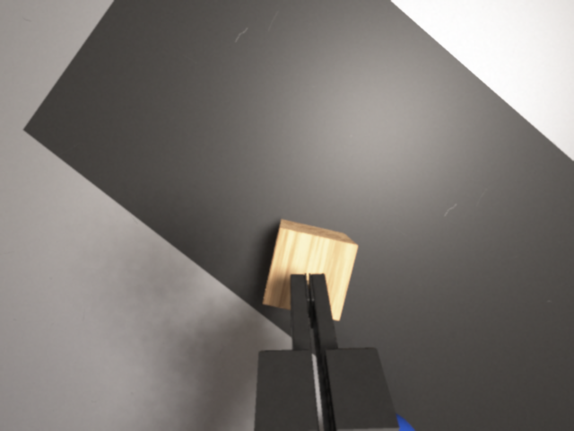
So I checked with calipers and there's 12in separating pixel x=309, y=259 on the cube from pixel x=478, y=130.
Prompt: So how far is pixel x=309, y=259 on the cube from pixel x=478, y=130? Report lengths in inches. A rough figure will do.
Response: 12in

